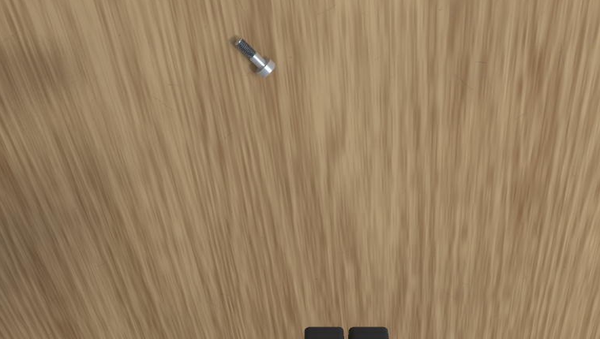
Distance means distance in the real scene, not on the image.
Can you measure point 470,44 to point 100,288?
~27.2cm

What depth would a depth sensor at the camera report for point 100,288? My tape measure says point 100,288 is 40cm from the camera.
From what you told me, 40cm.

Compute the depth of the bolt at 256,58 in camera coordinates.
Depth: 29.5cm.

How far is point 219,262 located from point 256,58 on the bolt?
Straight line: 14.4cm.

